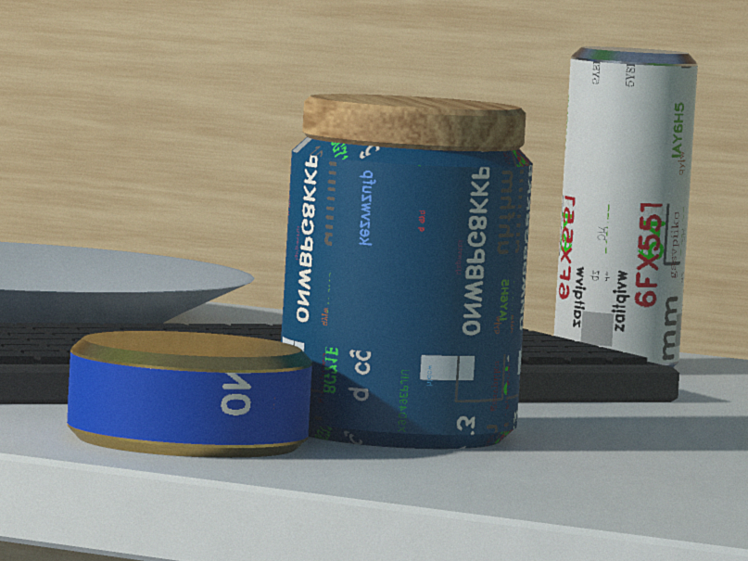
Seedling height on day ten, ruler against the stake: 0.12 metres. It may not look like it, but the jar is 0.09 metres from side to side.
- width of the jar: 0.09 metres
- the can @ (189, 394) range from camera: 1.67 metres
